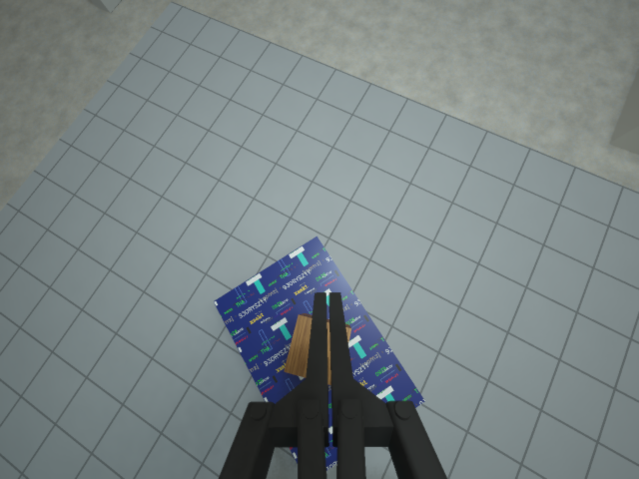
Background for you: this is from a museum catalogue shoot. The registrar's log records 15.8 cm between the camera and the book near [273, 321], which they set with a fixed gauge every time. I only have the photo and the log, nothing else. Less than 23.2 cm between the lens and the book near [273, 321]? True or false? true
